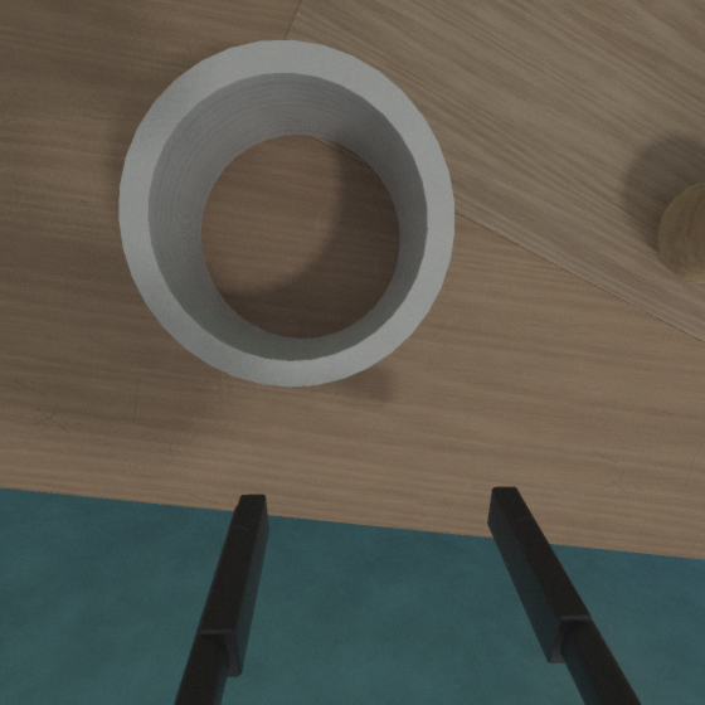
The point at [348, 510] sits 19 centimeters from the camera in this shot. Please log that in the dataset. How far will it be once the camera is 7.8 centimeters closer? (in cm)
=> 11.2 centimeters
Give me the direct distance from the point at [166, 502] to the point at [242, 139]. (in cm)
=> About 15 centimeters
